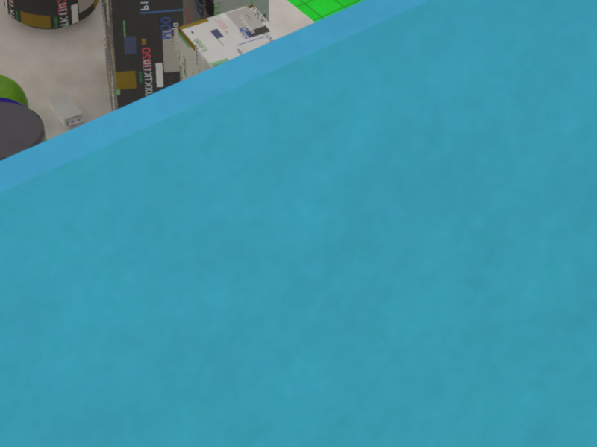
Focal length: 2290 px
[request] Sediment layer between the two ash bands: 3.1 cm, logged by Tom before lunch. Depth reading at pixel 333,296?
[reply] 126.7 cm
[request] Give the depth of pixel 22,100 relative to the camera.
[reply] 199.6 cm
